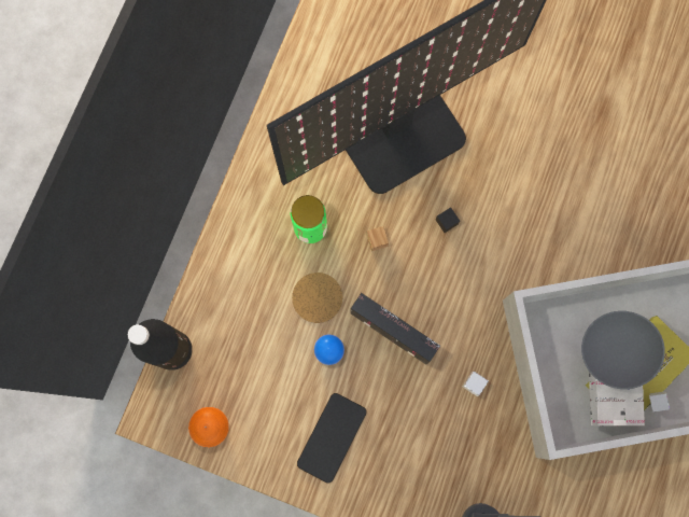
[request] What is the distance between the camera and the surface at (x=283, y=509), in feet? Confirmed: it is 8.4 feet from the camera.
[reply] 8.4 feet
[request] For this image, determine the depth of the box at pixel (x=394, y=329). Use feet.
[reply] approximately 5.5 feet
